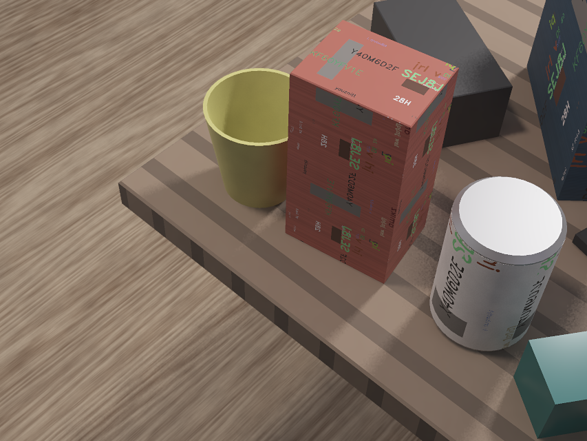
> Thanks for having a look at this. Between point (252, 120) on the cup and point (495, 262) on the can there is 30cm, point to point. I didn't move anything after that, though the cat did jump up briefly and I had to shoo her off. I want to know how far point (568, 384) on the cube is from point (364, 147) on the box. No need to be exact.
approximately 23cm
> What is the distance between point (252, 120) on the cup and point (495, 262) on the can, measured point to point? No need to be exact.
30cm
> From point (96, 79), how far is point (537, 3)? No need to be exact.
approximately 120cm
